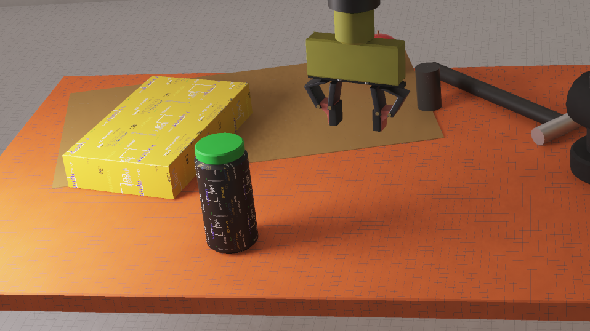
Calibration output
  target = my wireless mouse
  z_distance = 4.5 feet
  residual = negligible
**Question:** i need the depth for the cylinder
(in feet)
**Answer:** I'd say 6.3 feet.

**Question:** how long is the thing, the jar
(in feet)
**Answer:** About 0.5 feet.

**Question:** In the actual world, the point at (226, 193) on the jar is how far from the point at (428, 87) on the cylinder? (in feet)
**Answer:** Estimated: 1.6 feet.

